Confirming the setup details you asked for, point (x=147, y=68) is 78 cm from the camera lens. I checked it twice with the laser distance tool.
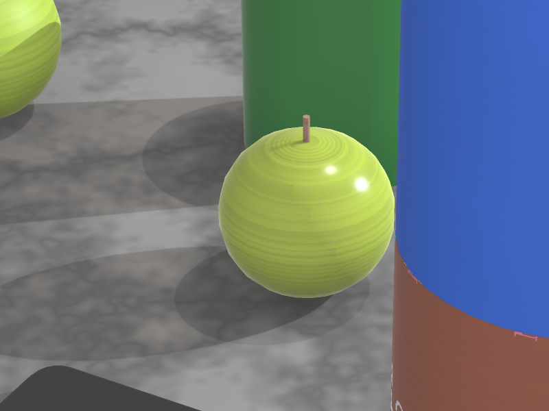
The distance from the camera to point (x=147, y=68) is 78 cm.
